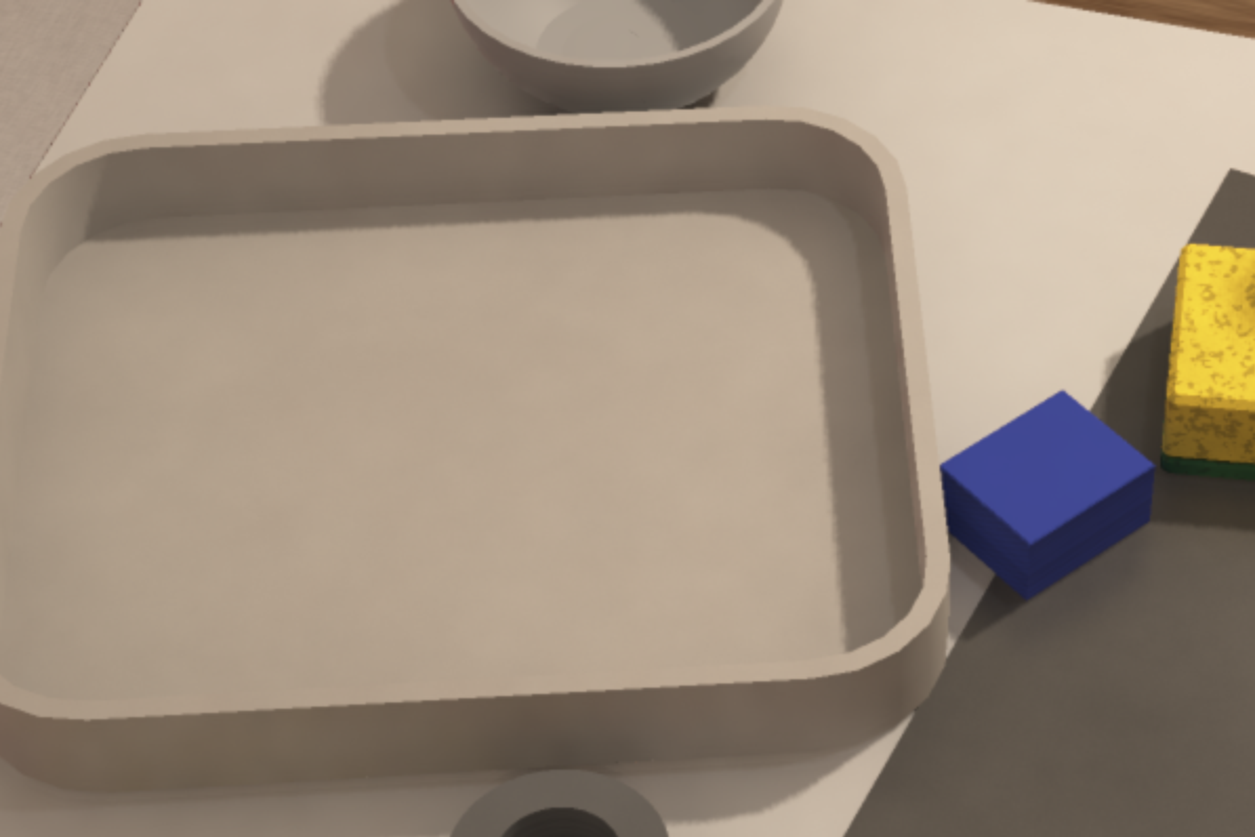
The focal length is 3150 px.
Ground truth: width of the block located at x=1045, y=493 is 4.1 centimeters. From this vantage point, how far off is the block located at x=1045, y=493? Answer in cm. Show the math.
True span ≈ 4.1 cm (given)
Opposite edges: (966, 543), (1123, 442)
Span in pixels = √((1123 - 966)² + (543 - 442)²) = 187 px
Depth = focal length · true span / span in pixels = 3150 · 4.1 / 187 = 69.1 cm
